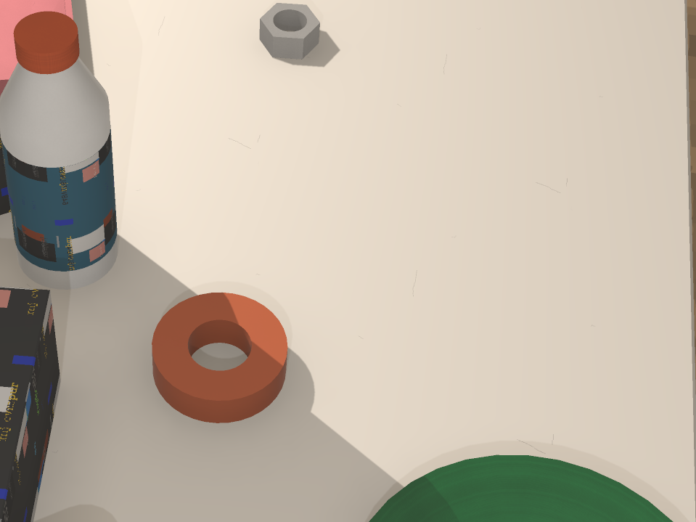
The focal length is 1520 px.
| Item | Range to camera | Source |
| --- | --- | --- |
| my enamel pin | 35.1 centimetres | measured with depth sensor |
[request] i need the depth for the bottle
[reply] 73.4 centimetres.
